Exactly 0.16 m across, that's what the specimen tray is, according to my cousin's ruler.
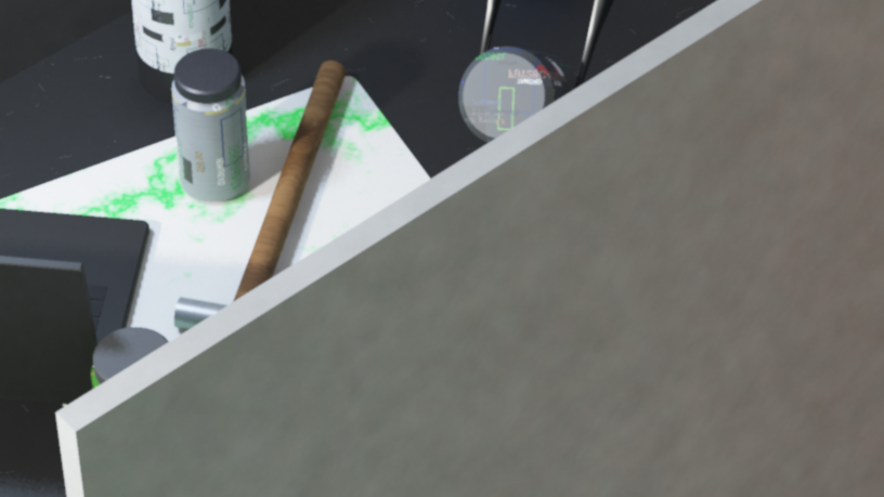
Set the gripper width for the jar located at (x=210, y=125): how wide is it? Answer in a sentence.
I'd say 0.06 m.
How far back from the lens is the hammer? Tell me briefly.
Depth: 2.56 m.
